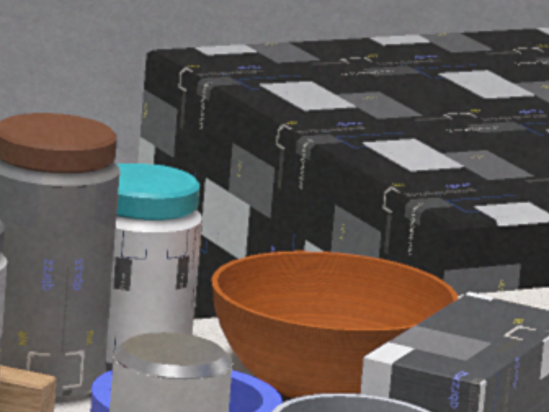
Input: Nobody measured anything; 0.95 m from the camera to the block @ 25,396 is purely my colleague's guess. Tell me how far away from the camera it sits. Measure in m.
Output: The block @ 25,396 has a depth from the camera of 2.07 m.
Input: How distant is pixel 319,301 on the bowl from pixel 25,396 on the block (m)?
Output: The straight-line distance between pixel 25,396 on the block and pixel 319,301 on the bowl is 0.21 m.
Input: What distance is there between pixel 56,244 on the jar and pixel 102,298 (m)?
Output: The Euclidean distance from pixel 56,244 on the jar to pixel 102,298 measures 0.05 m.
